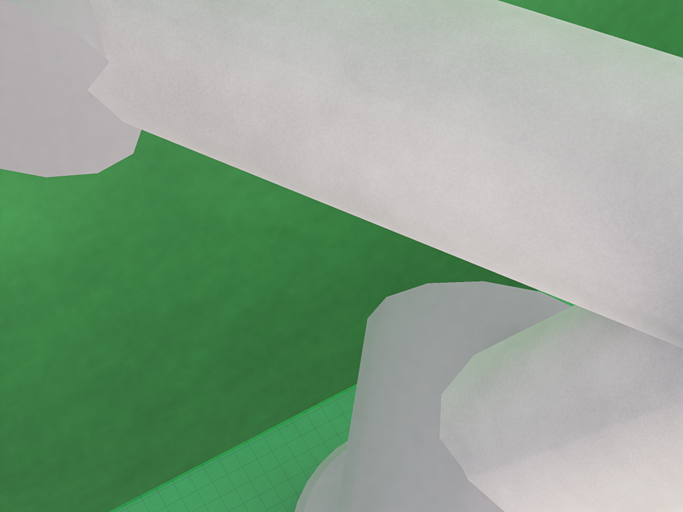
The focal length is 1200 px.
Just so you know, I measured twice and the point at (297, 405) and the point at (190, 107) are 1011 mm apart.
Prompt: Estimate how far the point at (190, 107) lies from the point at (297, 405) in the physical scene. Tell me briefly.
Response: From what you told me, 1011 mm.

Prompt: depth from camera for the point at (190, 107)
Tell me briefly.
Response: That's 377 mm.

